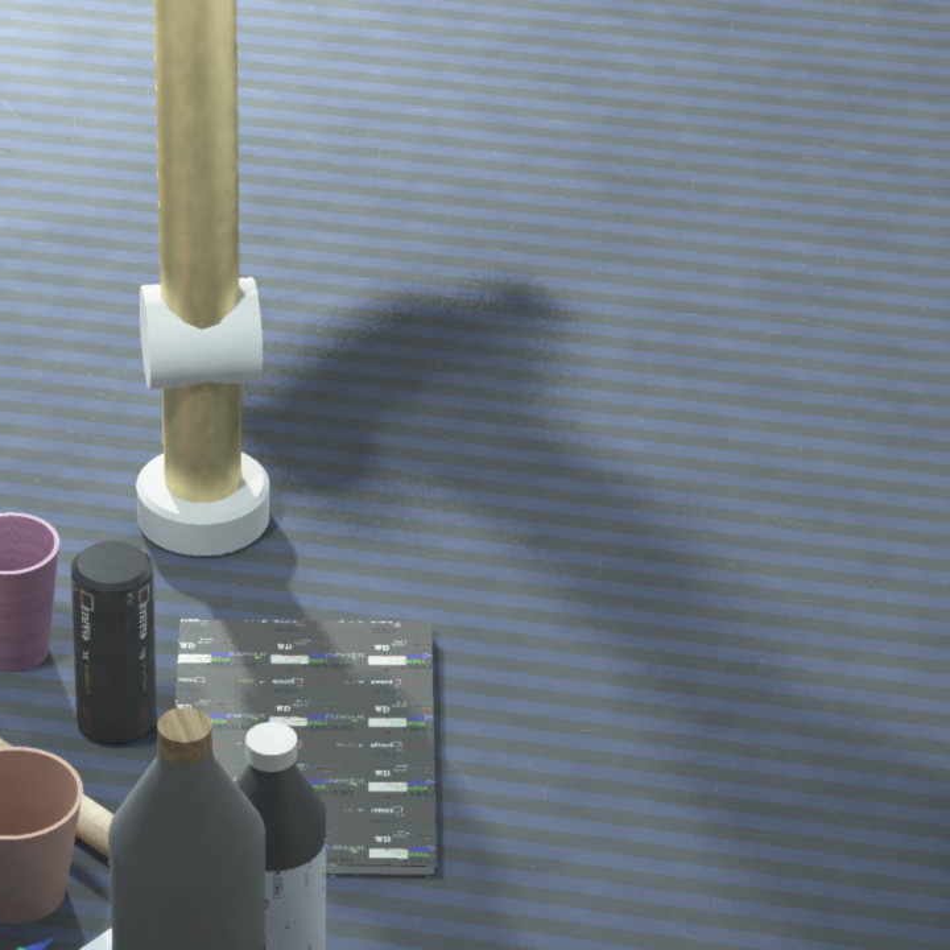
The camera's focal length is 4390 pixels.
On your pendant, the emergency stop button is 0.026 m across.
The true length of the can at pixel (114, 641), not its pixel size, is 0.14 m.
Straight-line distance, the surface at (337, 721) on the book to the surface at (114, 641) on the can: 0.17 m.
